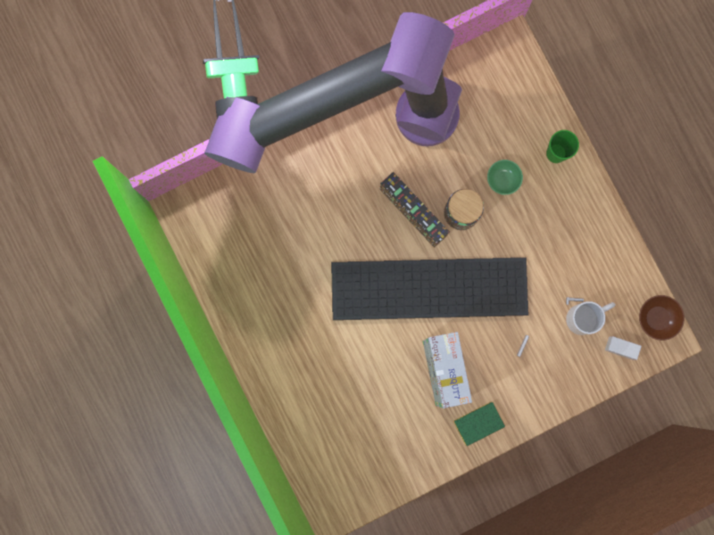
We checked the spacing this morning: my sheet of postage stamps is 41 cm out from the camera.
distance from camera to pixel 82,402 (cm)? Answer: roughly 333 cm
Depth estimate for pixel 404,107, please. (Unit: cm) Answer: roughly 259 cm
